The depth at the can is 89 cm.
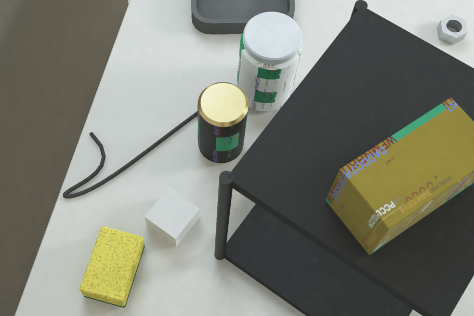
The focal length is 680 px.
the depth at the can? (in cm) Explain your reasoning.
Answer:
Distance = 89.0 cm (your figure)
No estimate is needed, so the answer is 89.0 cm.
